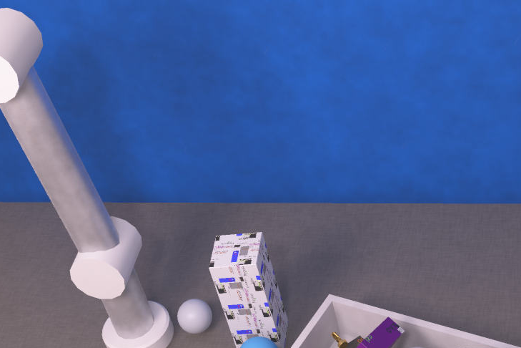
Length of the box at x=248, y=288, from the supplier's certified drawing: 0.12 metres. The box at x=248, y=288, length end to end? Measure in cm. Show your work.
True span ≈ 12.0 cm (as stated)
No estimate is needed, so the answer is 12.0 cm.
